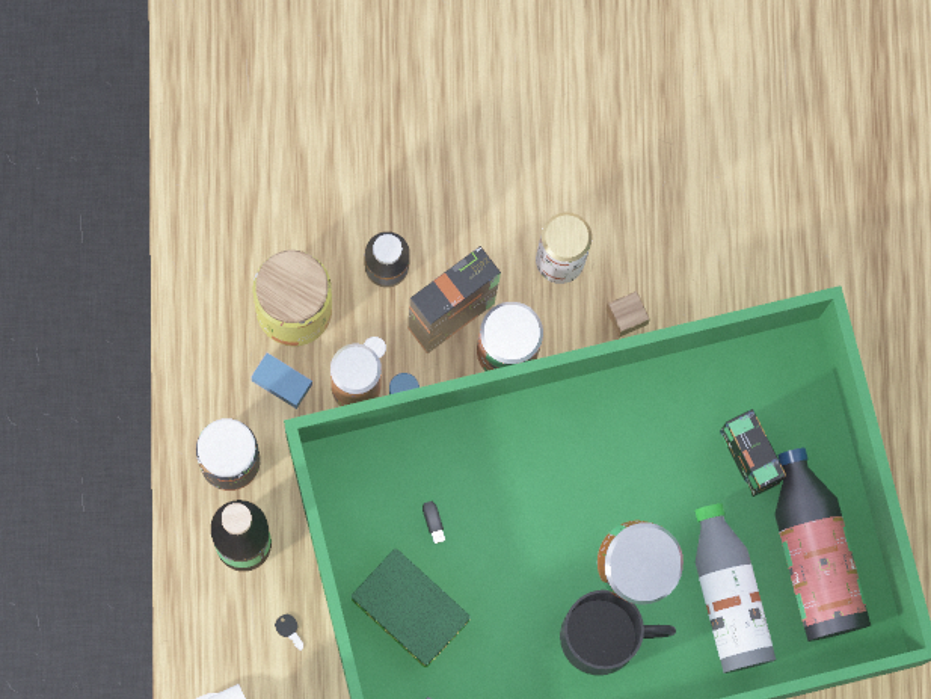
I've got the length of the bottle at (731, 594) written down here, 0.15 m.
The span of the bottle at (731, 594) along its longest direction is 0.15 m.
